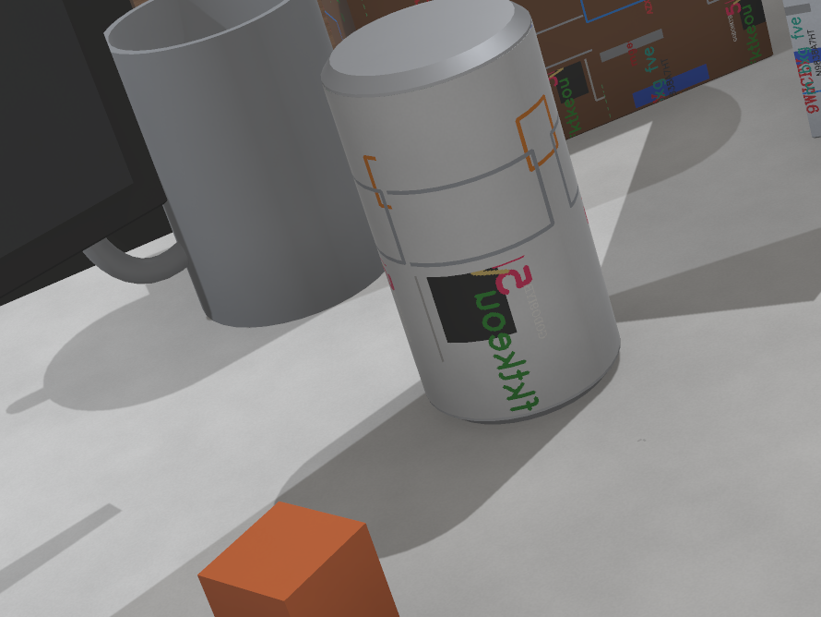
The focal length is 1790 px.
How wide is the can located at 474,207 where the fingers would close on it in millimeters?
64mm.

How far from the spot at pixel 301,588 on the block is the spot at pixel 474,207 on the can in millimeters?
127mm.

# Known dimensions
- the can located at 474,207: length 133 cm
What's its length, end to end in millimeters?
I think there's been a mix-up: it looks like 133mm, not 133 cm.

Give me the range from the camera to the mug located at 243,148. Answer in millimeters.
641mm.

